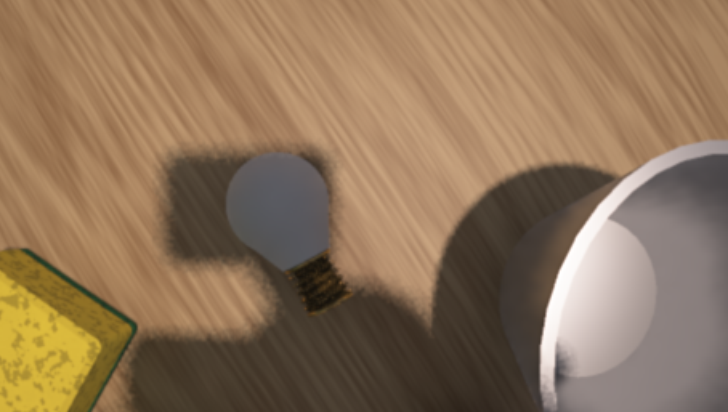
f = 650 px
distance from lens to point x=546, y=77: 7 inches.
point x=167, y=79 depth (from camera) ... 7 inches.
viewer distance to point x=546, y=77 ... 7 inches.
